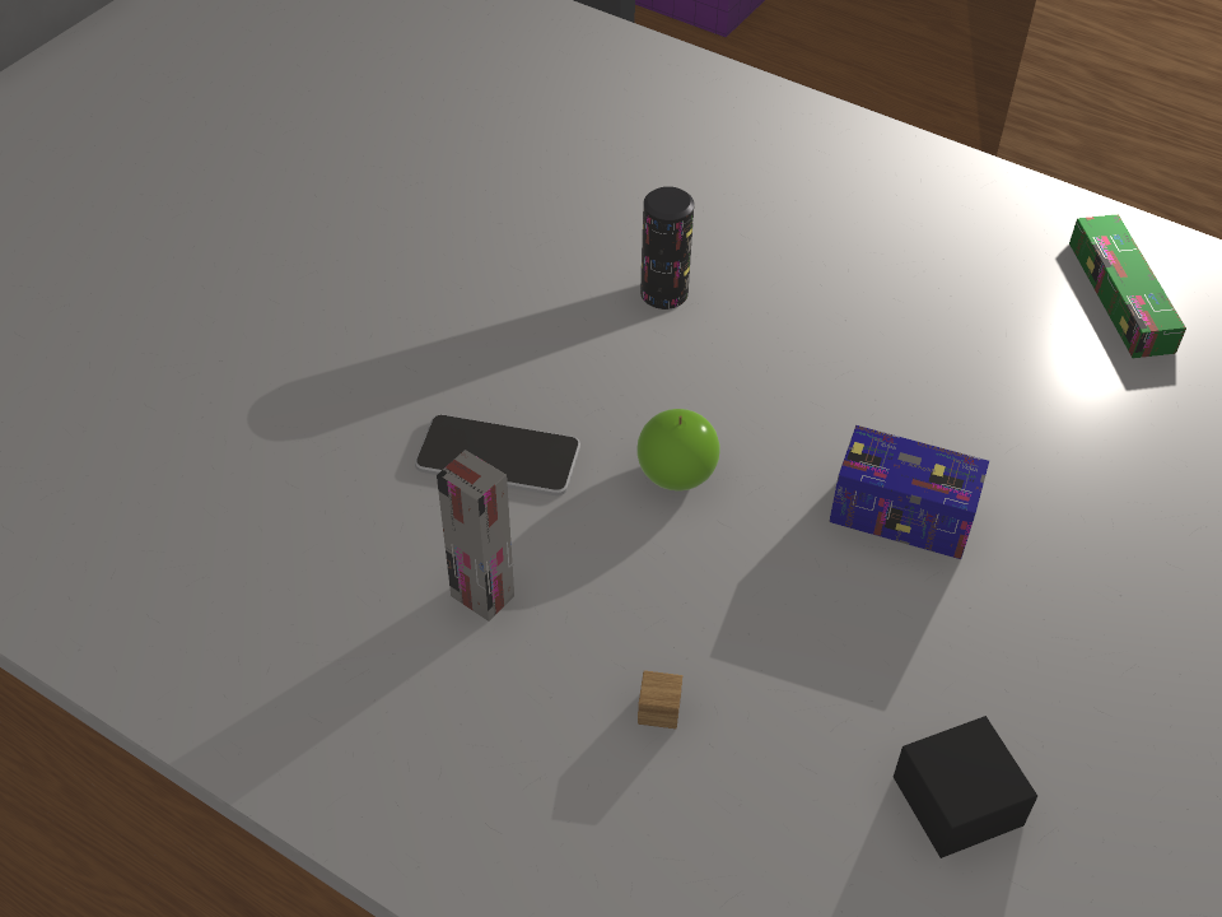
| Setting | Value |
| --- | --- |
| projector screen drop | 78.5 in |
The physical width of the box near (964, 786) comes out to 3.6 in.
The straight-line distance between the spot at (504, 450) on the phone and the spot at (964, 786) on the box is 21.9 in.
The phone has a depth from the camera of 58.3 in.
